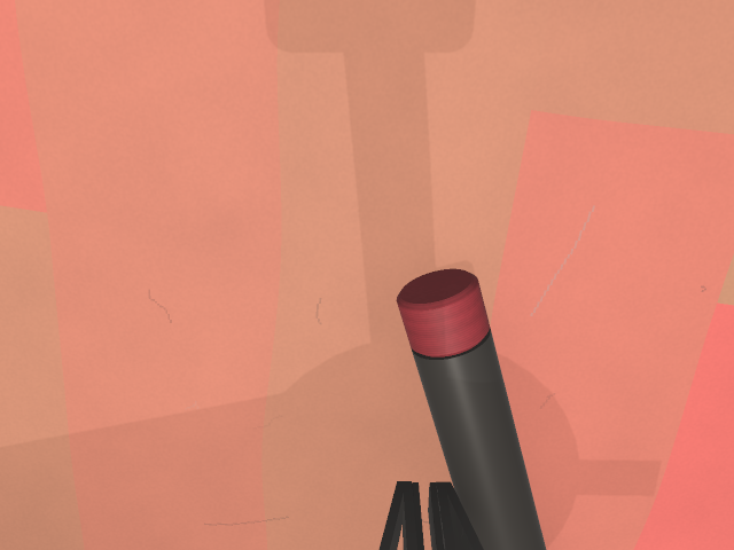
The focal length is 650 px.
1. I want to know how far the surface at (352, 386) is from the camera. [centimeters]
~14.7 cm
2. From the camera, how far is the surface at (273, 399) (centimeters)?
~14.9 cm
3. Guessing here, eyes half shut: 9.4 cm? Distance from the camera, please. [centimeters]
~14.9 cm
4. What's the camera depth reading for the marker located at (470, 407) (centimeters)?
~12.9 cm
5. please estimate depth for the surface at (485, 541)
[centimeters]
~14.4 cm
